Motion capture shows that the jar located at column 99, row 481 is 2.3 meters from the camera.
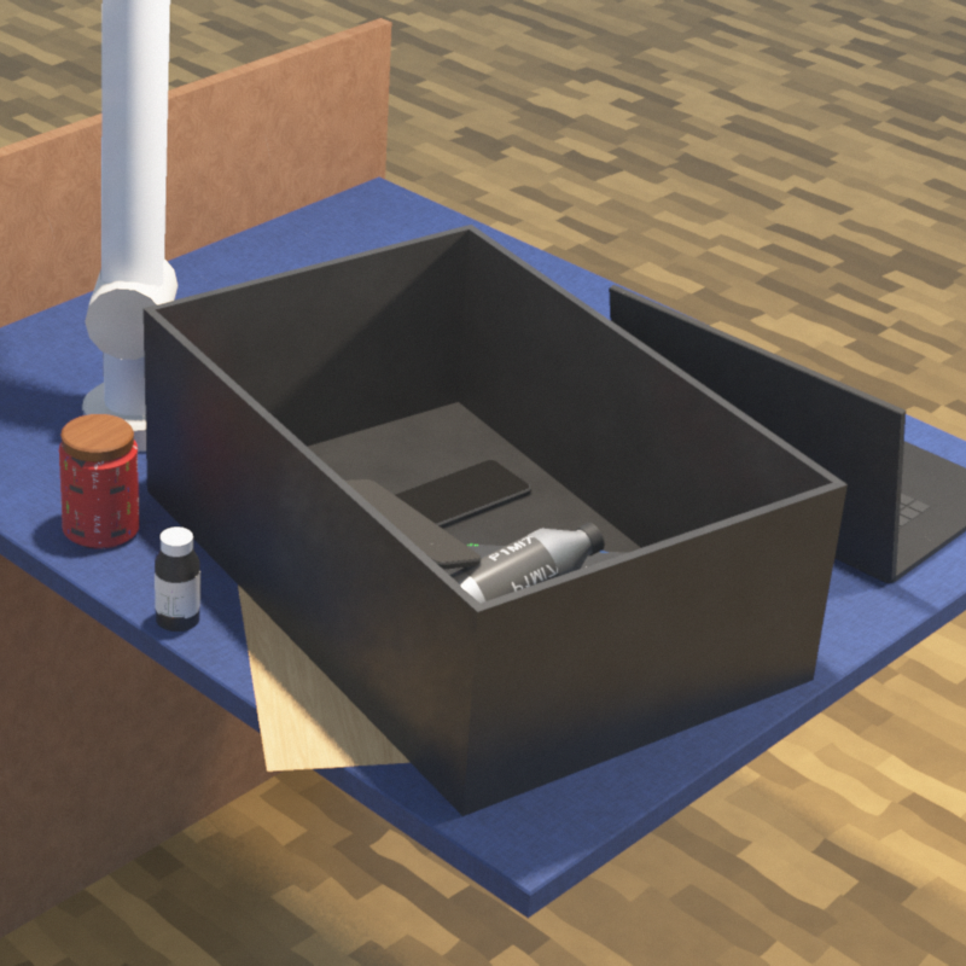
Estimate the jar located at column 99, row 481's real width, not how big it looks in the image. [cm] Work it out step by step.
Distance from the camera = 230.0 cm, as given
Opposite edges: (61, 482), (137, 480)
Size in pixels = sqrt((137 - 61)**2 + (482 - 480)**2) = 76 px
Focal length ~ 2290 px
True size = distance from the camera * size in pixels / focal length = 230.0 * 76 / 2290 = 7.6 cm
